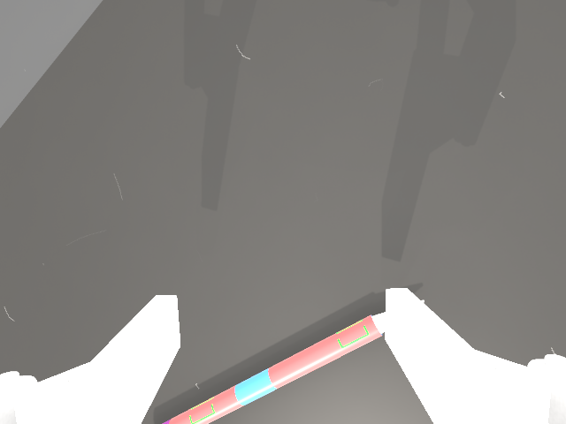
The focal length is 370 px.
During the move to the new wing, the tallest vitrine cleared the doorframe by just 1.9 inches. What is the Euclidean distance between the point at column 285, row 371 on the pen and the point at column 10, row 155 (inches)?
6.8 inches
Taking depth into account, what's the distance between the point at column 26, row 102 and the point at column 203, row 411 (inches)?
6.8 inches
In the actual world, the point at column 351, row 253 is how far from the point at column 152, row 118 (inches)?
4.3 inches
